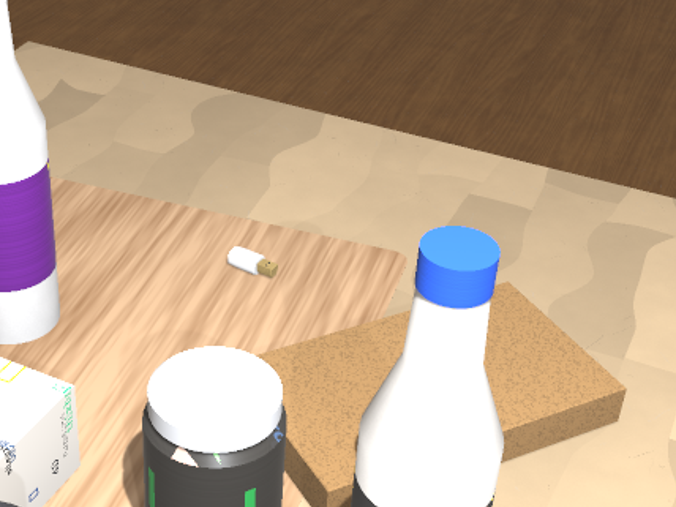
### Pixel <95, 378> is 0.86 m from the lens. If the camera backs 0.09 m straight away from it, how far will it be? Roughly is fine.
0.95 m

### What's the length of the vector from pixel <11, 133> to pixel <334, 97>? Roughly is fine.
2.14 m

